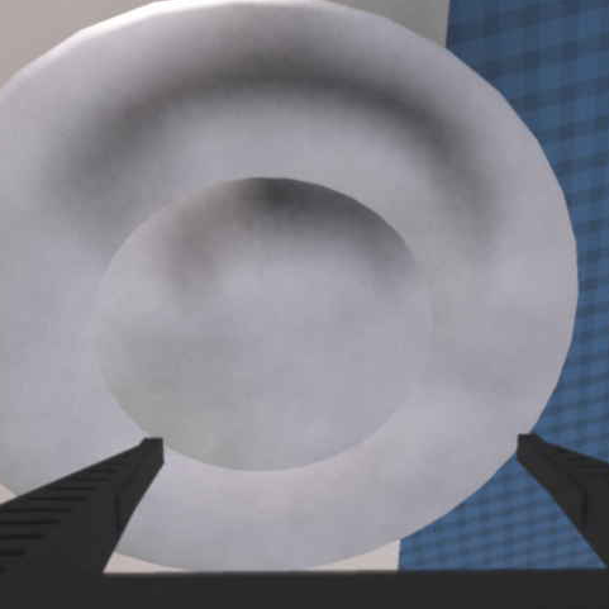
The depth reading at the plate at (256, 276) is 17 cm.
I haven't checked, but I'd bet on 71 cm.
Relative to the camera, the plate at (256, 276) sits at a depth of 17 cm.
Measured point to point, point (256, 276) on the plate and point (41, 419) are 10 cm apart.
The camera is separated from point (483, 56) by 15 cm.
